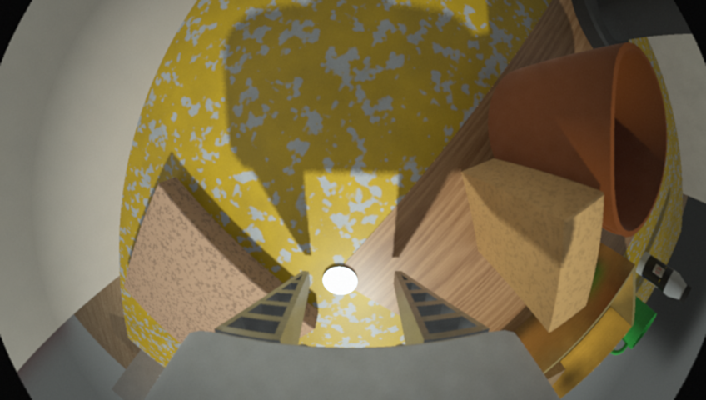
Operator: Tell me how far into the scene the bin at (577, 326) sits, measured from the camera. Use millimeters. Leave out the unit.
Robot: 123
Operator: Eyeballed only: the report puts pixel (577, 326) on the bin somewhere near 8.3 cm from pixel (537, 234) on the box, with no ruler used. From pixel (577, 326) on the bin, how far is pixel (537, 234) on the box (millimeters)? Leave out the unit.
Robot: 178
